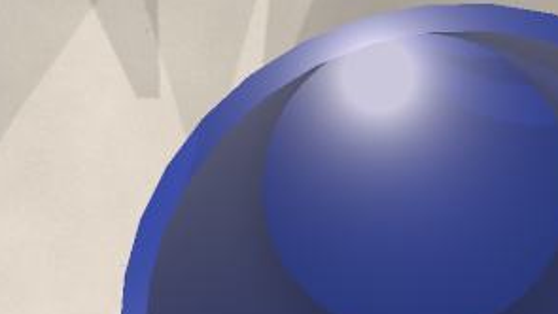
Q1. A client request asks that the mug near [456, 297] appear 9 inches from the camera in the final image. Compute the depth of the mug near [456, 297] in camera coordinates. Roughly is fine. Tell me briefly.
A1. In camera coordinates, the mug near [456, 297] has a depth of 8 inches.

